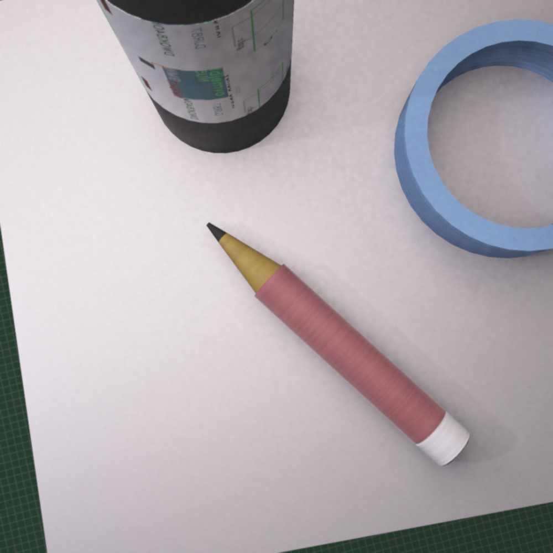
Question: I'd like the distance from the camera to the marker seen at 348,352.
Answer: 251 mm

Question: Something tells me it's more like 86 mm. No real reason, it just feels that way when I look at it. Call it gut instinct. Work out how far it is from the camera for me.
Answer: 251 mm

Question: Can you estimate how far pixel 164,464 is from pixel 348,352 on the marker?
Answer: 90 mm

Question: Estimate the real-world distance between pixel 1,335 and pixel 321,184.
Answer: 1440 mm

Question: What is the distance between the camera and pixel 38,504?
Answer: 1497 mm

